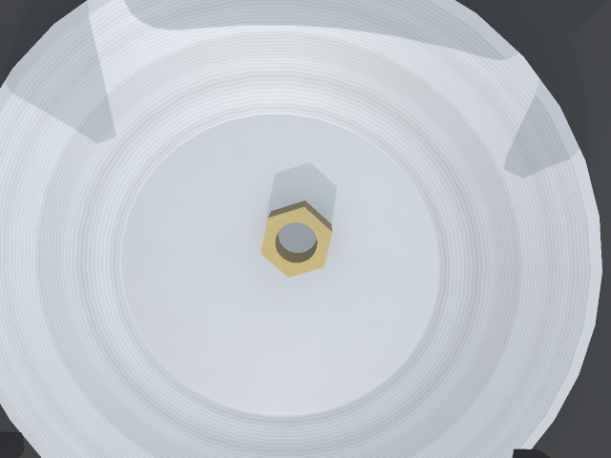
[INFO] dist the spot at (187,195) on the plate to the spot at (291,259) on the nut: 3.8cm.
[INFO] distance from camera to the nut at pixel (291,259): 14.6cm.
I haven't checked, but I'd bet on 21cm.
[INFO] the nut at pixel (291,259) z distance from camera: 14.6cm.
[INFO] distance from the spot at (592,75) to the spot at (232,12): 10.5cm.
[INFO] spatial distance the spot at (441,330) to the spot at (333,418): 4.8cm.
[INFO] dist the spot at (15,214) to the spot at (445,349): 13.6cm.
